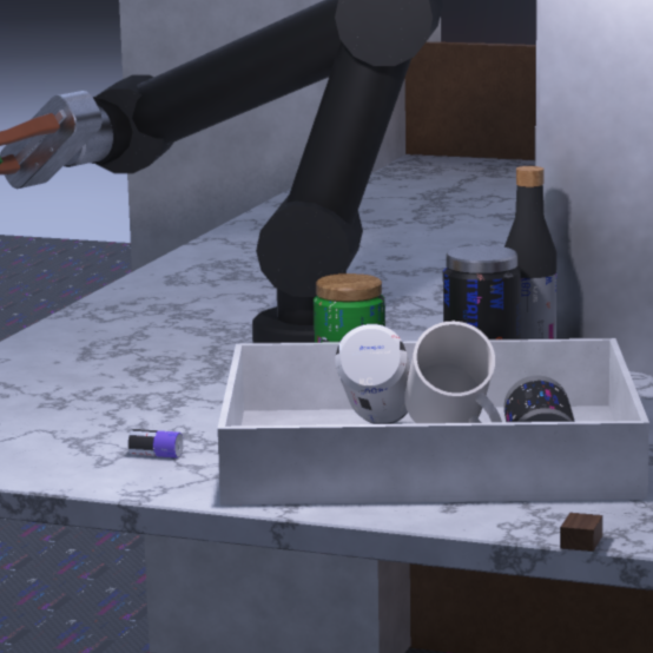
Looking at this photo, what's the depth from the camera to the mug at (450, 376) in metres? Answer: 2.21
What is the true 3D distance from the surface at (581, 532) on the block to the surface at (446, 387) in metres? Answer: 0.29
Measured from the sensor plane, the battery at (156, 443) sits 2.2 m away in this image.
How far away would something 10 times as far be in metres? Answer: 22
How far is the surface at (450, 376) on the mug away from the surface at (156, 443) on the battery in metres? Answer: 0.3
